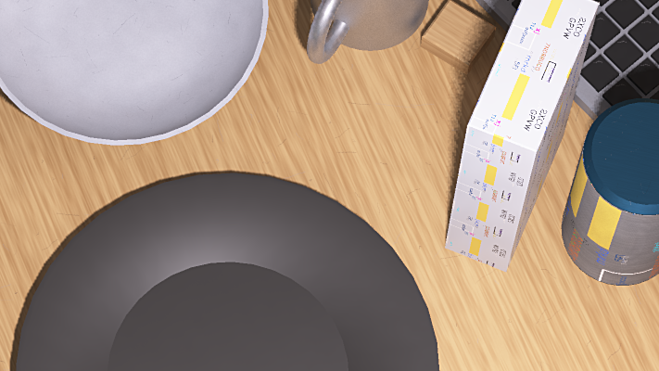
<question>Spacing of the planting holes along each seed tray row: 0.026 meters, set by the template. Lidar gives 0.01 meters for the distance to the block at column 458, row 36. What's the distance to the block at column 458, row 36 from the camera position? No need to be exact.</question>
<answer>I think there's been a mix-up: it looks like 1.7 meters, not 0.01 meters.</answer>
